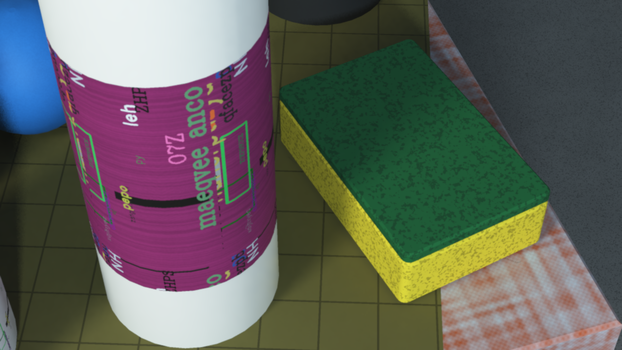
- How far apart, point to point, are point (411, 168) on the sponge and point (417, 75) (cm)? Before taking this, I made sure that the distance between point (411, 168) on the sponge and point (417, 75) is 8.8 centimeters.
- 8.8 centimeters.
